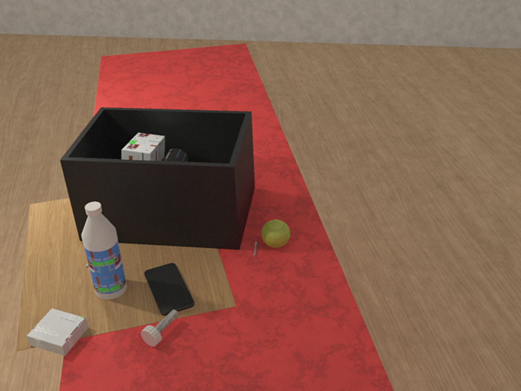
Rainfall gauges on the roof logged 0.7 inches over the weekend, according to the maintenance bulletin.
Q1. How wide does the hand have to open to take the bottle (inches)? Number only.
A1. 2.6

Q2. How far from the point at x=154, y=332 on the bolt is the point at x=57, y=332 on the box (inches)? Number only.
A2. 7.4

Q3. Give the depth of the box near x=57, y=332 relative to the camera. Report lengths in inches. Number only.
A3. 46.3

